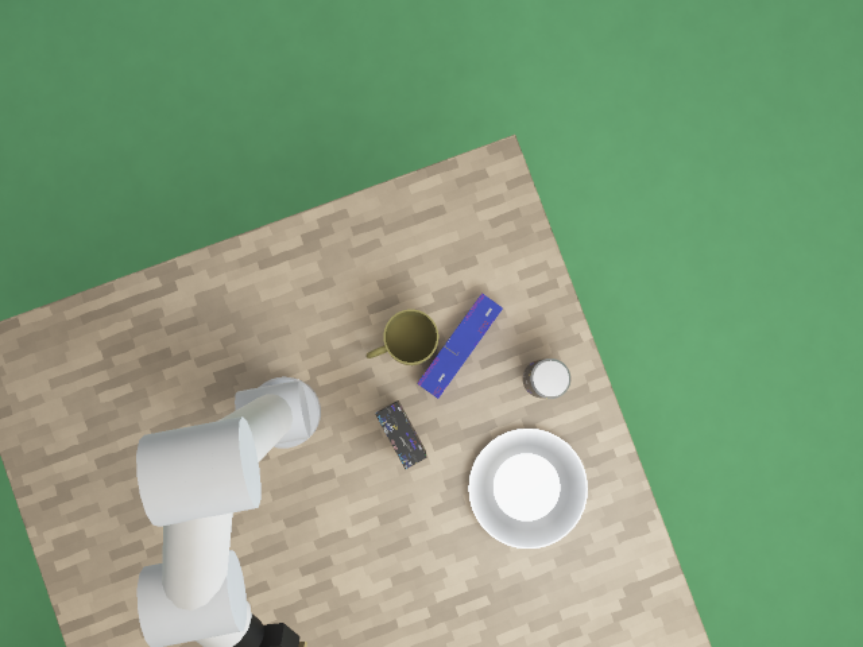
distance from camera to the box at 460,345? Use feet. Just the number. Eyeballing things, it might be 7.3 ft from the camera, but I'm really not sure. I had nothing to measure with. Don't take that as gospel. 5.3
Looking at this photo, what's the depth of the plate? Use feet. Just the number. 5.4
